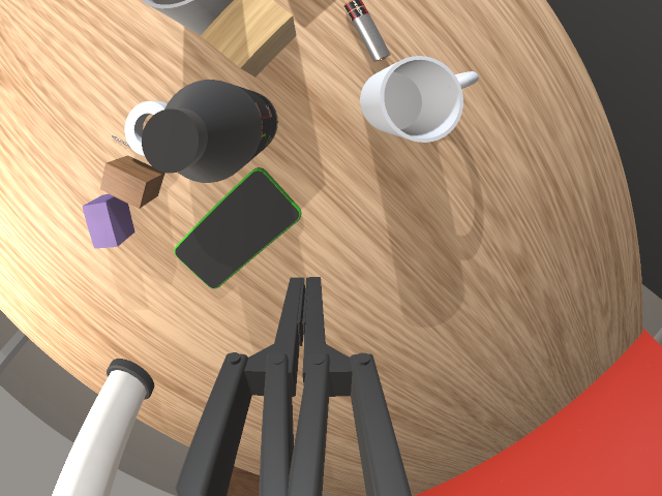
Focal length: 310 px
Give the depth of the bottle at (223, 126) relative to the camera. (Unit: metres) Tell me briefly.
Close to 0.146 meters.

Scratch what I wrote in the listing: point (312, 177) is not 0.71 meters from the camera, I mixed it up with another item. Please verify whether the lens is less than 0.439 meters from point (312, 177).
yes

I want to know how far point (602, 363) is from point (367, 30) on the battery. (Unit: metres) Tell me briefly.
Looks like 0.903 meters.

